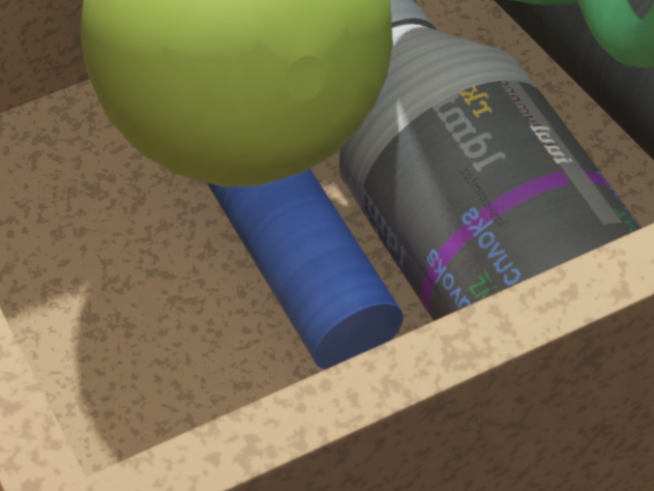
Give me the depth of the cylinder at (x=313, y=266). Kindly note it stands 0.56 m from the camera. The distance between the lens and the cylinder at (x=313, y=266) is 0.56 m.
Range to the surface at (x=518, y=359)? The depth of the surface at (x=518, y=359) is 0.414 m.
